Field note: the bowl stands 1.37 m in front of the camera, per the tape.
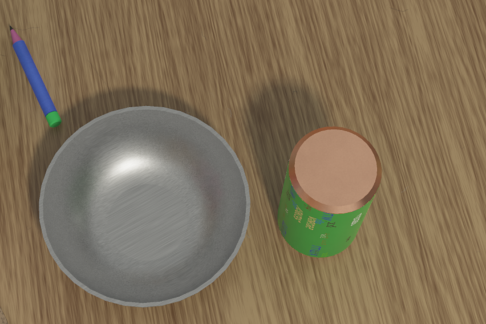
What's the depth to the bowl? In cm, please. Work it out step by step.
Distance = 137.0 cm, as given
No estimate is needed, so the answer is 137.0 cm.
